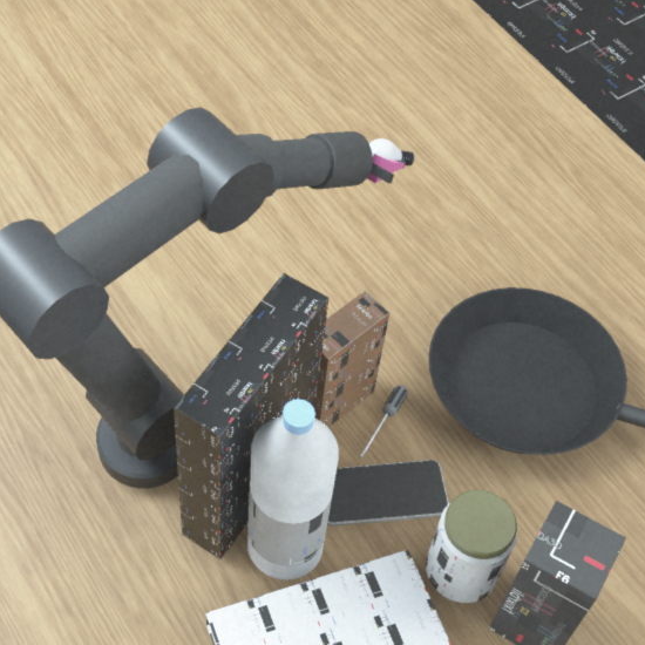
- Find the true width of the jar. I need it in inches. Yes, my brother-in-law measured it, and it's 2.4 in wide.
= 2.4
